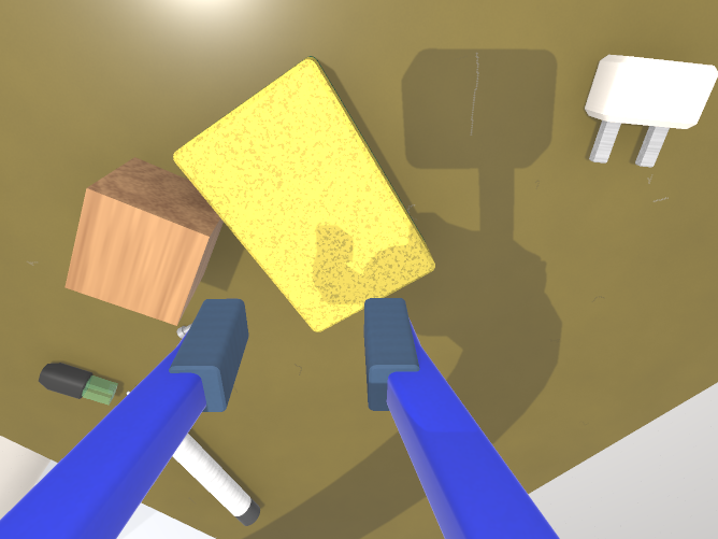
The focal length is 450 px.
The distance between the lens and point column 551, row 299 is 250 millimetres.
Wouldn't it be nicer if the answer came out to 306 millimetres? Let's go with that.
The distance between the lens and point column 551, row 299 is 250 millimetres.
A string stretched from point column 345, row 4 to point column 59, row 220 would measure 164 millimetres.
